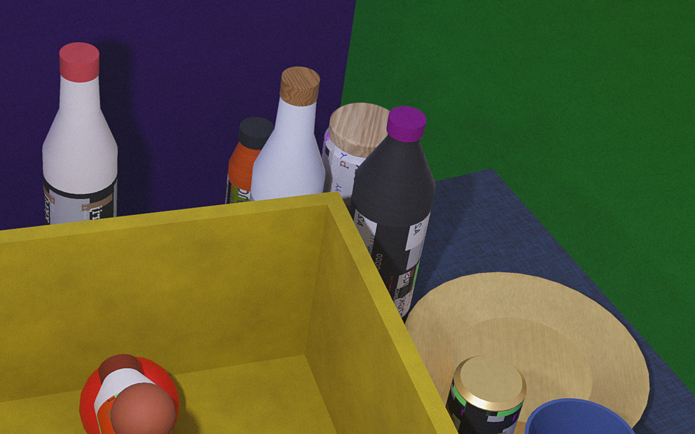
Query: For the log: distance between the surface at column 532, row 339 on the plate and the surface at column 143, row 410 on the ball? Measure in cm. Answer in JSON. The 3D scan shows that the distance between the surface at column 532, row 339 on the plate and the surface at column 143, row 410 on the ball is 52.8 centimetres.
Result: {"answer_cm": 52.8}
